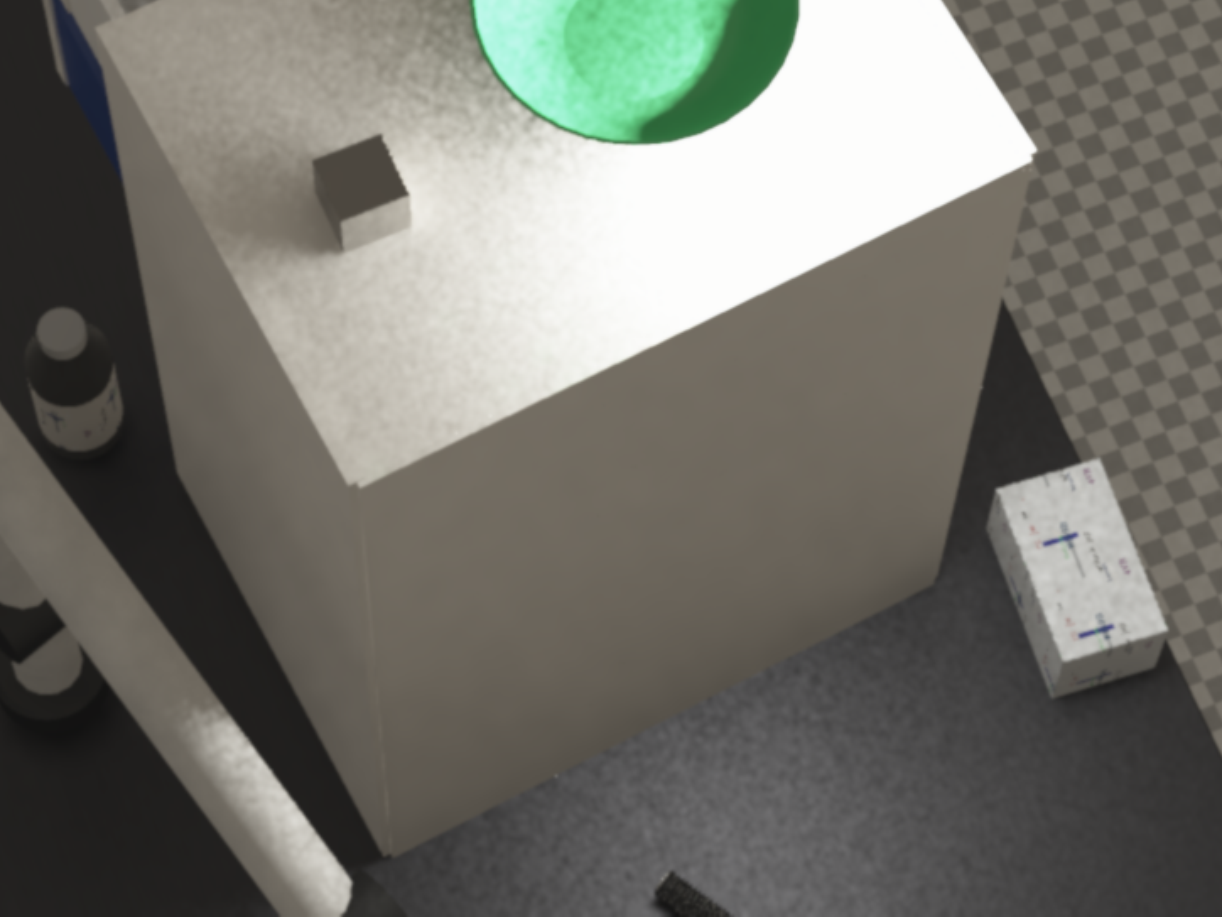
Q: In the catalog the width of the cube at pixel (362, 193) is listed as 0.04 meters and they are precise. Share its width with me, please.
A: You said it's 0.04 meters.
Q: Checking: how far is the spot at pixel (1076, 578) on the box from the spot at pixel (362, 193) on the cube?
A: It comes to 0.67 meters.
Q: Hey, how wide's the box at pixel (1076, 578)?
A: 0.08 meters
